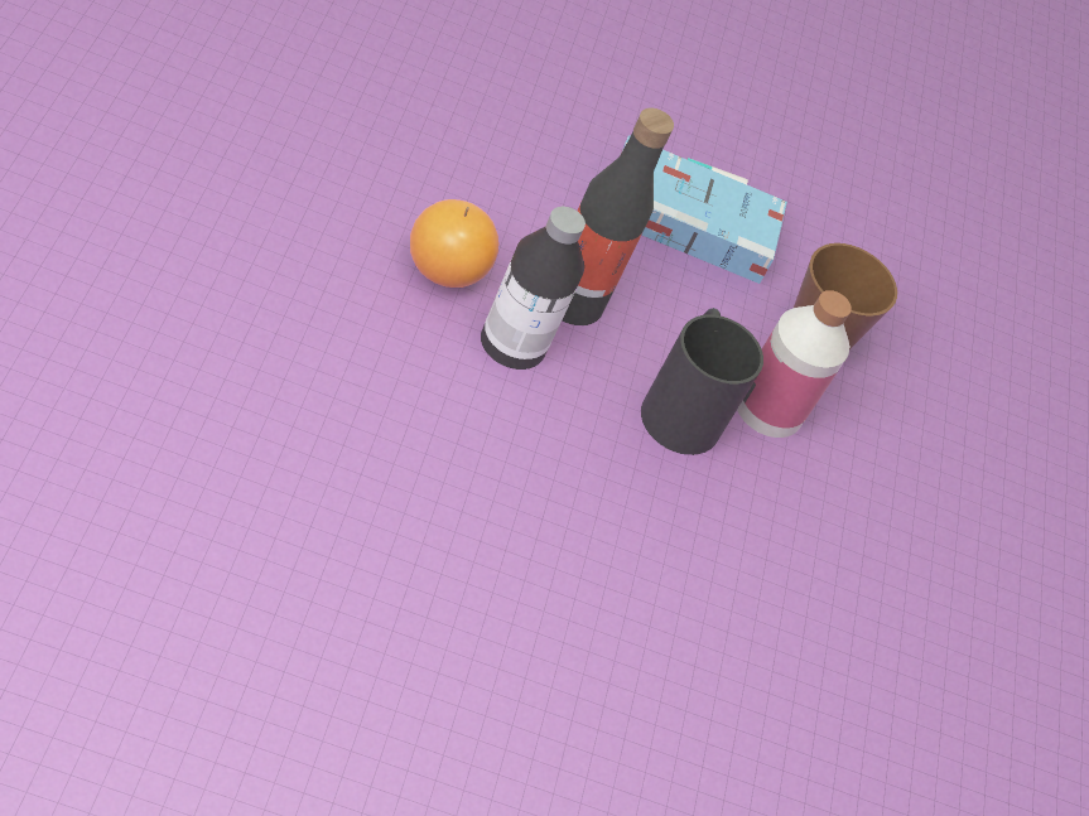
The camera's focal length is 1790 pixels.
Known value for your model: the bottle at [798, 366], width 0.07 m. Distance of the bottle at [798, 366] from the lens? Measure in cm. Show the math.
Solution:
True size = 7.0 cm (given)
Edge pixels: (766, 341), (829, 383)
Size in pixels = √((829 - 766)² + (383 - 341)²) = 76 px
Depth = focal length × true size / size in pixels = 1790 × 7.0 / 76 = 164.9 cm
